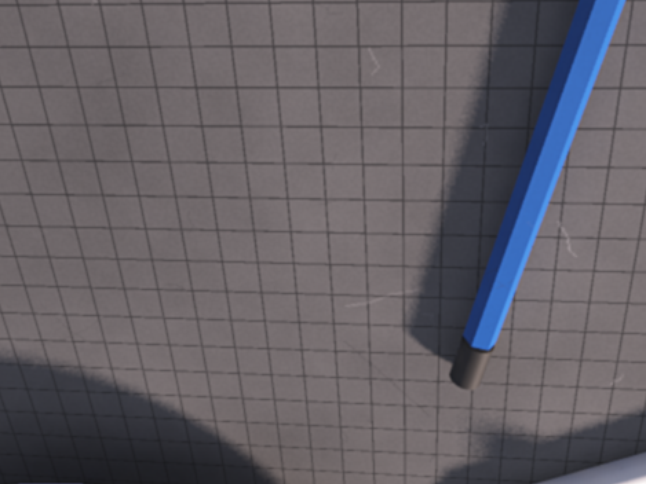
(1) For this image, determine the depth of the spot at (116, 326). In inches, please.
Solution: Looks like 8.1 inches.
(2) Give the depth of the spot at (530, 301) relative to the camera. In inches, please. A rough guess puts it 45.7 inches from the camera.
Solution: It's 7.2 inches away.
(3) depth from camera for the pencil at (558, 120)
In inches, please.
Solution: It's 5.9 inches away.
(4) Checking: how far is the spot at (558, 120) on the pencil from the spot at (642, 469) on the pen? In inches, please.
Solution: Looks like 4.3 inches.
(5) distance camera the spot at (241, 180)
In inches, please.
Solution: I'd say 7 inches.
